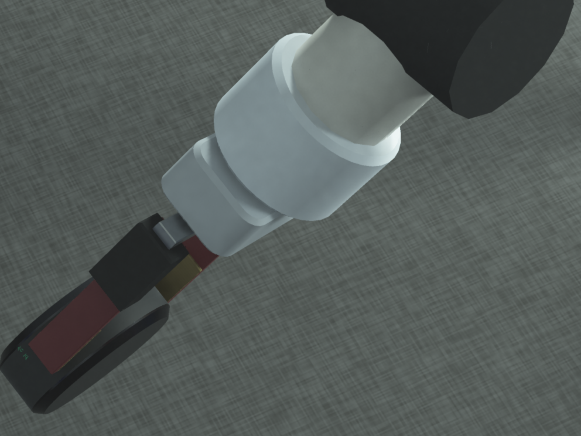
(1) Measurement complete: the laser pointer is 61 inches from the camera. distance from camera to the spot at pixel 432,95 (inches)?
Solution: 32.8 inches
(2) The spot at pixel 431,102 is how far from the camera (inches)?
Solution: 53.6 inches
